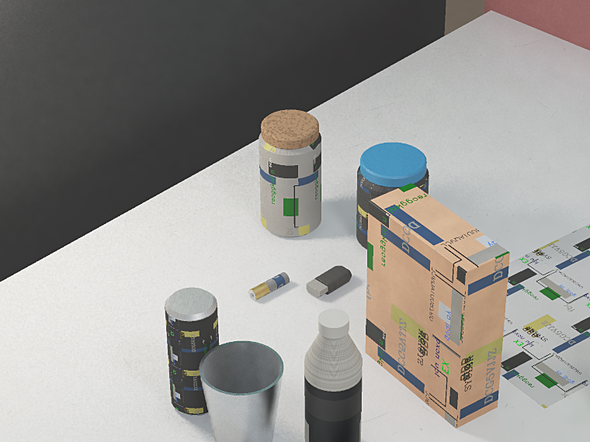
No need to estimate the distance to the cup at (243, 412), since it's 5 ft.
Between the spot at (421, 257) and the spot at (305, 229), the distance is 1 ft.
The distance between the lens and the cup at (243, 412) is 5 ft.
